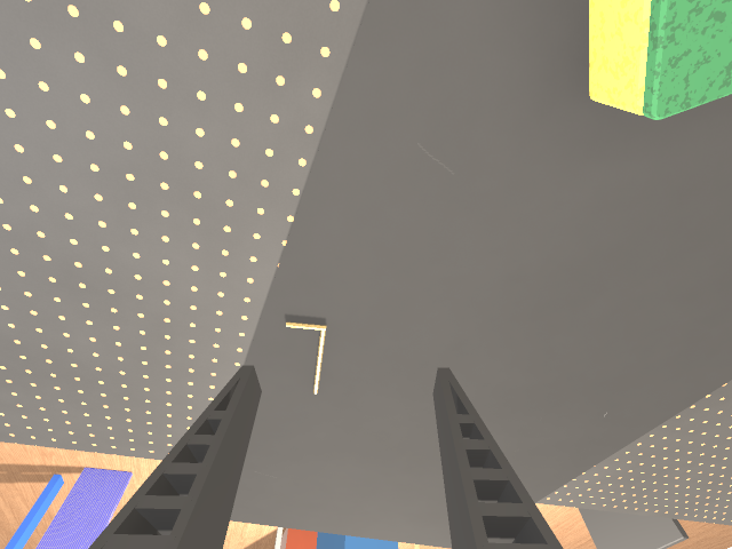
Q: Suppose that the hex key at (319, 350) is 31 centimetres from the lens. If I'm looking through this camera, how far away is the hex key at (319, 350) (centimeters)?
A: 31 centimetres
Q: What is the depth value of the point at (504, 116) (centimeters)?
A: approximately 20.4 centimetres
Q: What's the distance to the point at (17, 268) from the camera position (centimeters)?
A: approximately 25.7 centimetres
